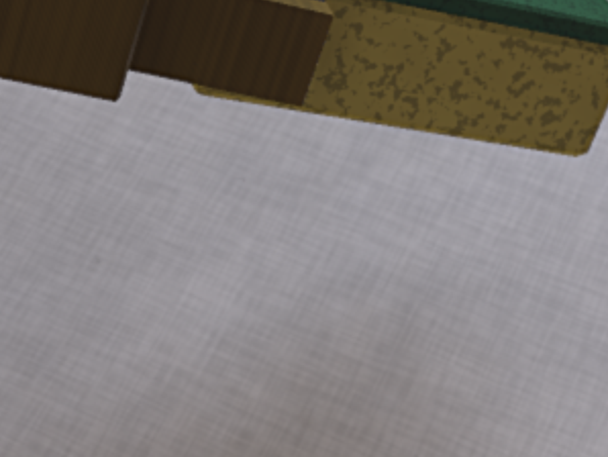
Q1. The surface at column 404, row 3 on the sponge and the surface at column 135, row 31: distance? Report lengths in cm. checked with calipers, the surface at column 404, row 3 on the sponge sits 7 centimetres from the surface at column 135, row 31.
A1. Straight-line distance, the surface at column 404, row 3 on the sponge to the surface at column 135, row 31: 7 centimetres.

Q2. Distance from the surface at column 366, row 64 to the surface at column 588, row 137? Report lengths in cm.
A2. Taking depth into account, the surface at column 588, row 137 and the surface at column 366, row 64 are 7 centimetres apart.

